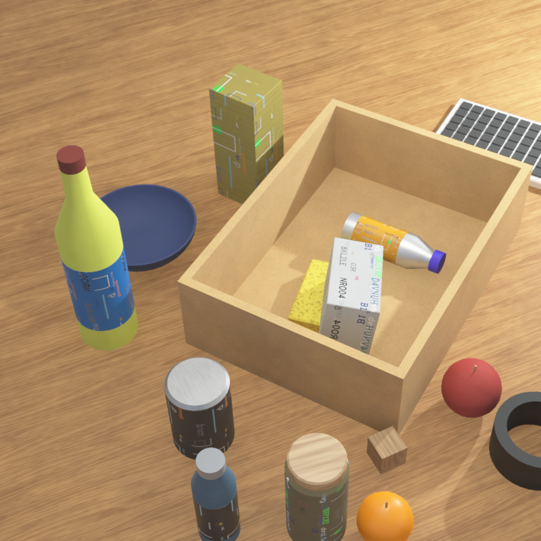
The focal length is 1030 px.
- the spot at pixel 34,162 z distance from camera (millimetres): 1577
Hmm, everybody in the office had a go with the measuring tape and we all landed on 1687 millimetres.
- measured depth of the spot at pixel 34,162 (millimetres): 1687
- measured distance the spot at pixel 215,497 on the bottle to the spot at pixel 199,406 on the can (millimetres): 120
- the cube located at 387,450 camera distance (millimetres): 1256
